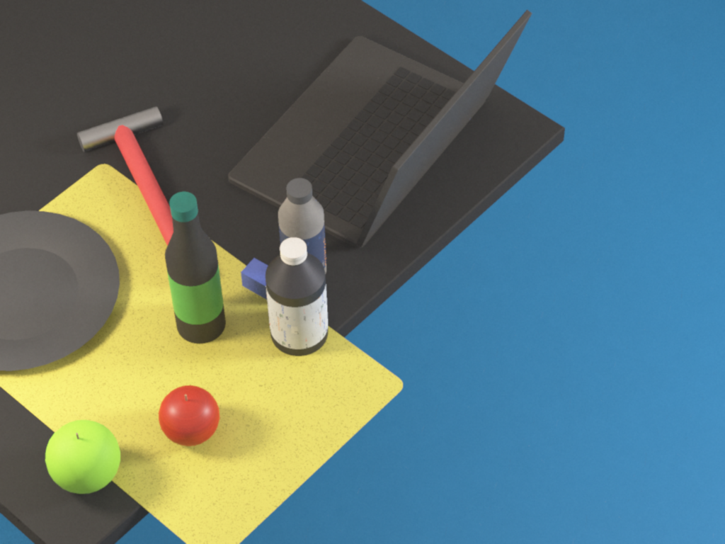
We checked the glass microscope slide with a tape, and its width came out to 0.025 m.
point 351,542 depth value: 2.71 m.
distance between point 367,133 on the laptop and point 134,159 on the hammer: 0.31 m.
